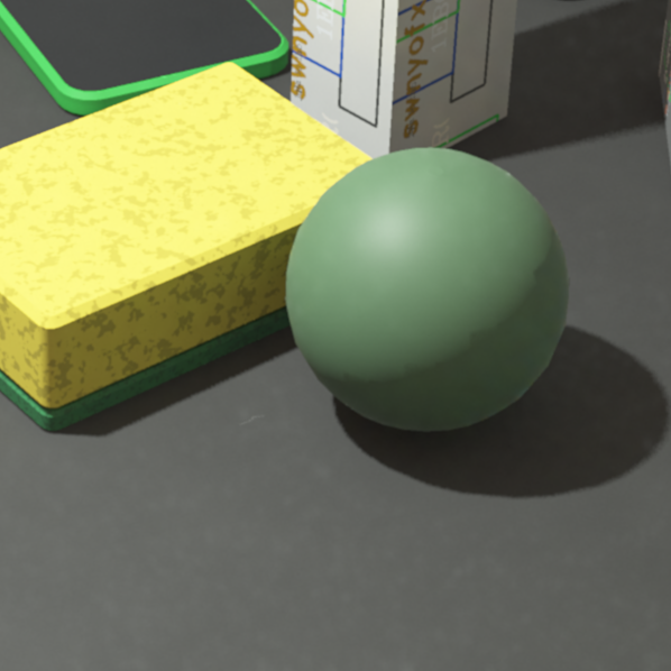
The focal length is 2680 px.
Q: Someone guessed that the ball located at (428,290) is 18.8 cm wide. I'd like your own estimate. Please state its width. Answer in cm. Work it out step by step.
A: Depth ≈ 61.9 cm
Endpoints: (286, 289), (568, 289)
Size in the image = 568 - 286 = 282 px
Real size = depth × size in the image / focal length = 61.9 × 282 / 2680 = 6.5 cm
